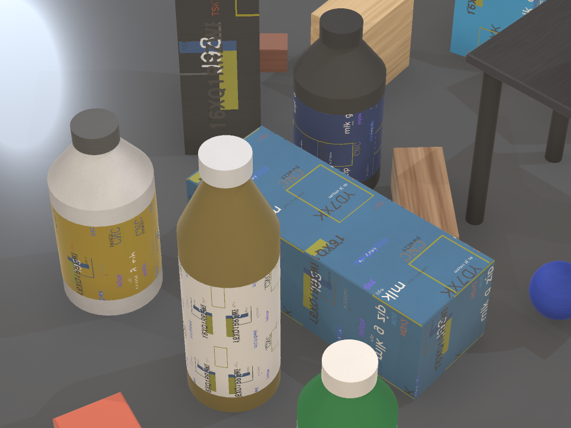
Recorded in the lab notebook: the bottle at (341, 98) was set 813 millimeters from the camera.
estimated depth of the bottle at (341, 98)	813 millimeters
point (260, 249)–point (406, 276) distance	102 millimeters
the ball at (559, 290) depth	773 millimeters
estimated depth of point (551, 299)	775 millimeters
